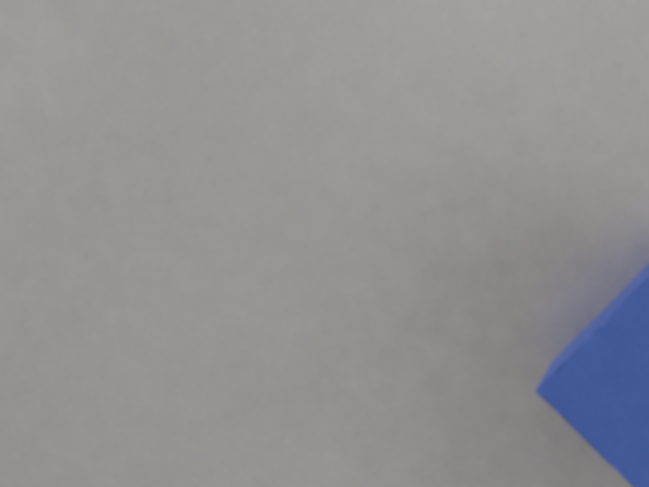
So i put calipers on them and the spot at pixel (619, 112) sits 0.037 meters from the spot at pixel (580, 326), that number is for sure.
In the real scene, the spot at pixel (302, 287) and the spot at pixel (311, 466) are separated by 0.032 meters, point to point.
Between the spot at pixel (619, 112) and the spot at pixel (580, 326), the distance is 0.037 meters.
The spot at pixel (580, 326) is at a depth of 0.193 meters.
